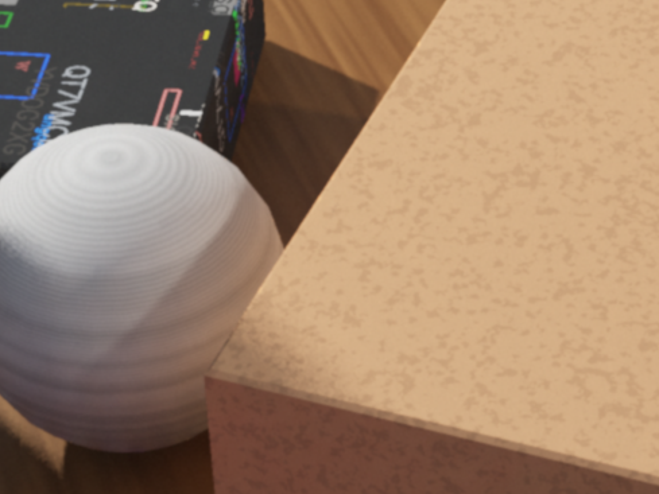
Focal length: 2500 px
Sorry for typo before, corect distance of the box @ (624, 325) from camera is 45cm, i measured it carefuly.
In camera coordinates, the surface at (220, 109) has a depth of 63.2cm.
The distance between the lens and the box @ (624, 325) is 45cm.
